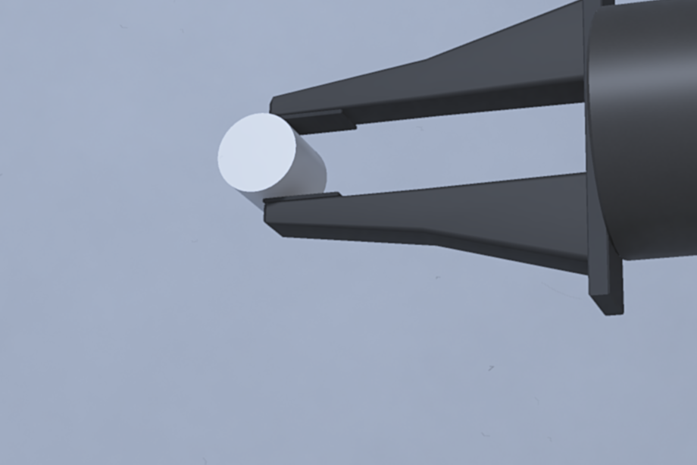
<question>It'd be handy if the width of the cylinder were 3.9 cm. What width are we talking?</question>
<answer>Close to 2.9 cm.</answer>
